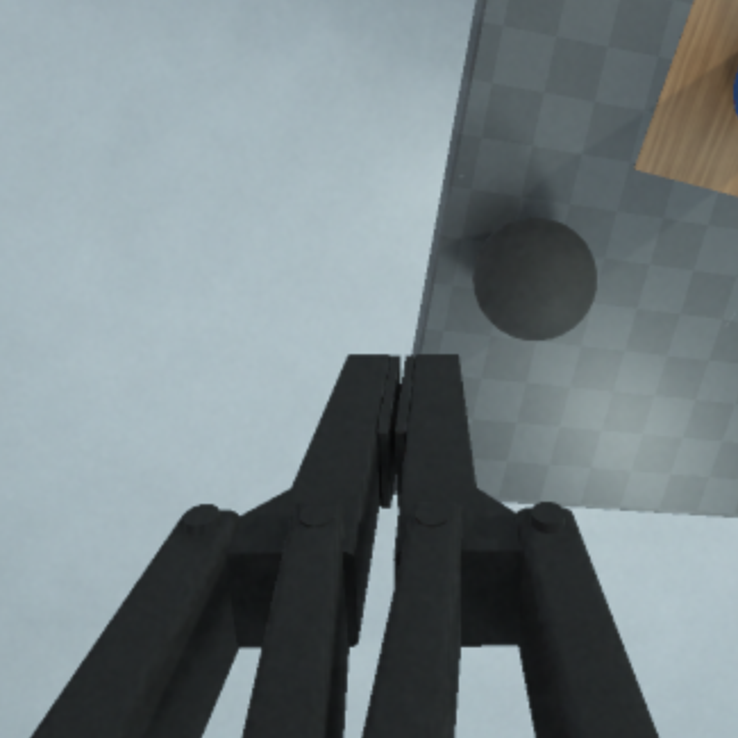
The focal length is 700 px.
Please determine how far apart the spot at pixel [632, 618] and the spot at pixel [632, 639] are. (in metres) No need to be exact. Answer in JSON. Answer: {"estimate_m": 0.07}
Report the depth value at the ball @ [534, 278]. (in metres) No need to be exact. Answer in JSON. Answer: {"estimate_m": 0.37}
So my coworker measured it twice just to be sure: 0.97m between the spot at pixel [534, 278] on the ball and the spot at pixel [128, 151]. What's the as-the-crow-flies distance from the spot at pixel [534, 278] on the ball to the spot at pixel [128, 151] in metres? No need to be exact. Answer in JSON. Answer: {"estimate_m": 0.97}
